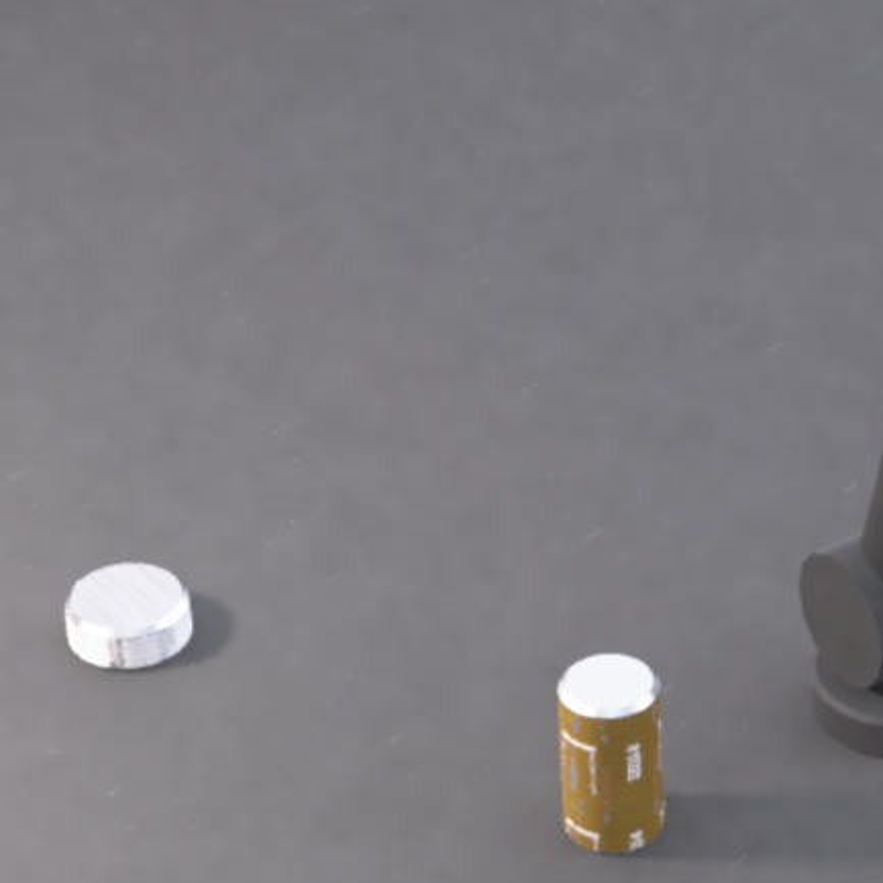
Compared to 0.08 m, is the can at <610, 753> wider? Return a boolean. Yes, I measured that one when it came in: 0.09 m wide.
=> true
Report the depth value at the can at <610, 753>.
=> The distance between the lens and the can at <610, 753> is 4.6 m.
